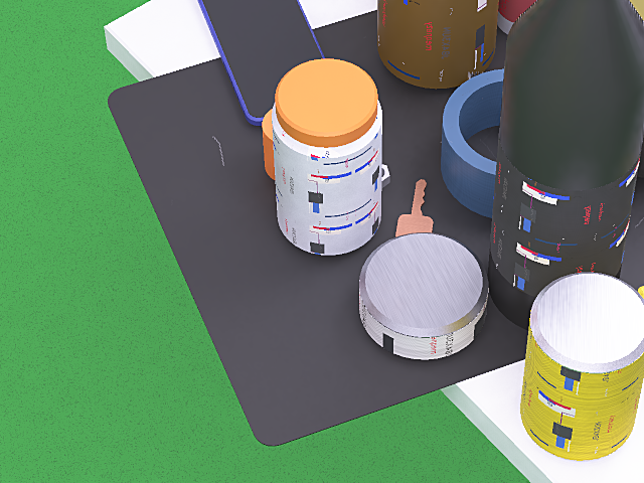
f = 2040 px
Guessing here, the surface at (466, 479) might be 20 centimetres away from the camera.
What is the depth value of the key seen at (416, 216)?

140.6 centimetres

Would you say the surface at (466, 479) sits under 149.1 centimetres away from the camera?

no

